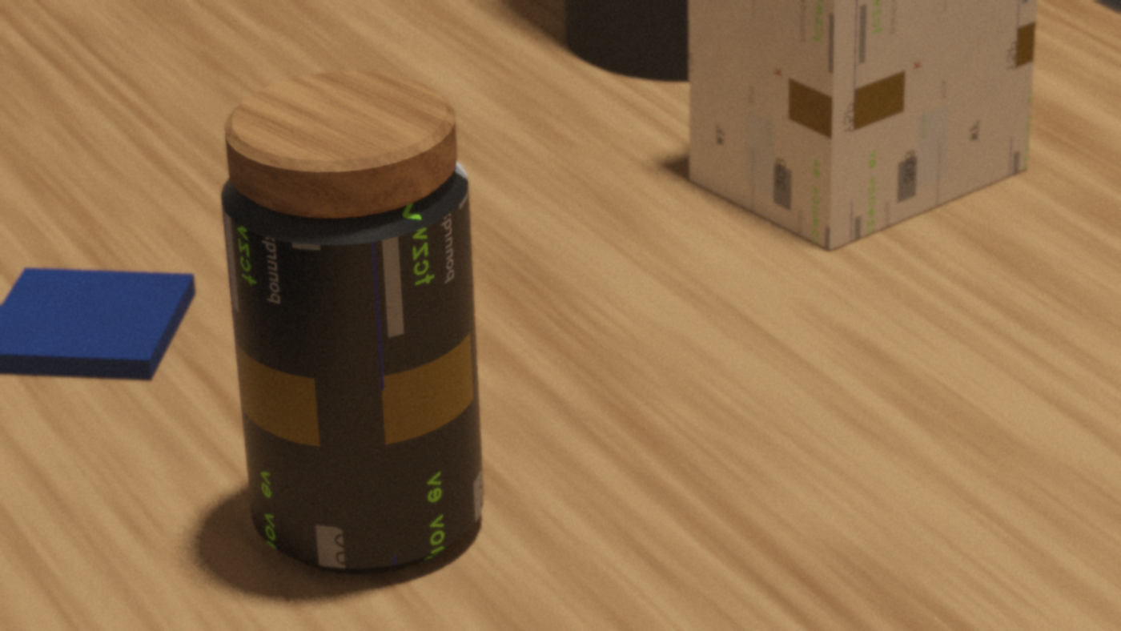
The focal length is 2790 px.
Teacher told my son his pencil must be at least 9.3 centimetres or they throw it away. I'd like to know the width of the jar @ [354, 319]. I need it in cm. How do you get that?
Distance from the camera ≈ 69.0 cm
Edges: (233, 328), (475, 316)
Apparent size = √((475 - 233)² + (328 - 316)²) = 242 px
Actual size = distance from the camera × apparent size / focal length = 69.0 × 242 / 2790 = 6.0 cm
